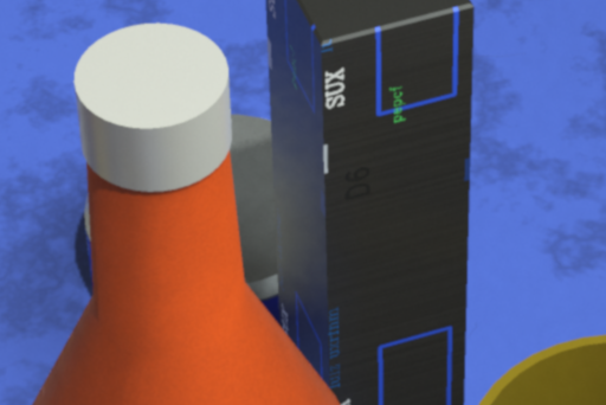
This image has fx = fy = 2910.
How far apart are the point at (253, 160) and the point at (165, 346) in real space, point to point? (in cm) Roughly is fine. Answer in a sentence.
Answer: Taking depth into account, the point at (253, 160) and the point at (165, 346) are 33 centimeters apart.
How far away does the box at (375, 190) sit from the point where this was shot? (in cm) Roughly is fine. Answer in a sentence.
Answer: In camera coordinates, the box at (375, 190) has a depth of 77 centimeters.
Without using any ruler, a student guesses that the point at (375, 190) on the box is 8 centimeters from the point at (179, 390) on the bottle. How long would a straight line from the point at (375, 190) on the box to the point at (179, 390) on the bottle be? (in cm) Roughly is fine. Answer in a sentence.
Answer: Taking depth into account, the point at (375, 190) on the box and the point at (179, 390) on the bottle are 18 centimeters apart.
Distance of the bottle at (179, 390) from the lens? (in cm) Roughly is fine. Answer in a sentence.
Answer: The bottle at (179, 390) is at a depth of 60 centimeters.
